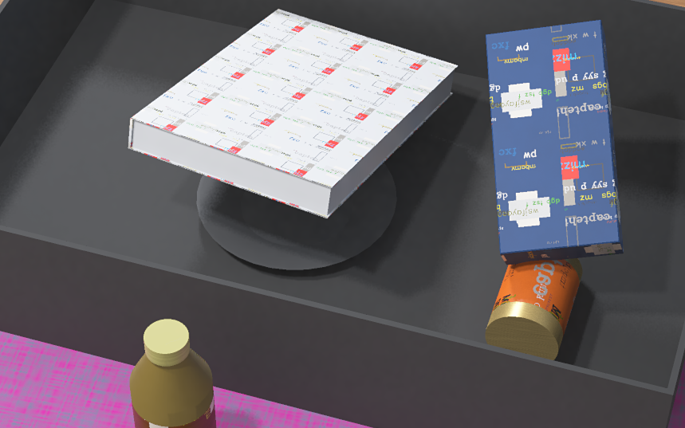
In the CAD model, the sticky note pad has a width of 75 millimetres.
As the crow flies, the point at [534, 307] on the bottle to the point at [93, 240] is 367 millimetres.
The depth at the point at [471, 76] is 1591 millimetres.
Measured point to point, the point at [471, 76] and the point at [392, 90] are 156 millimetres apart.
